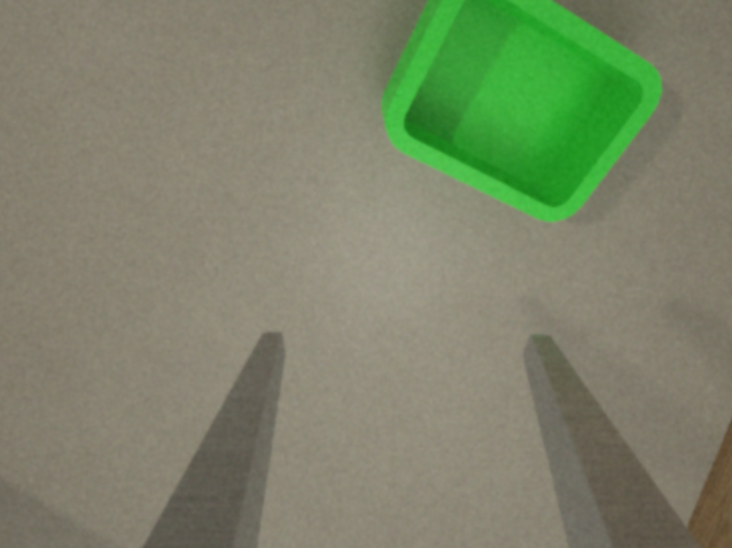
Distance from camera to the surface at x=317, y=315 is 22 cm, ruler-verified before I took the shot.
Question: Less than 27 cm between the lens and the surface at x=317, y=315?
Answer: yep

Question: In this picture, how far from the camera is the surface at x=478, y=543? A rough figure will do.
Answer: around 32 cm

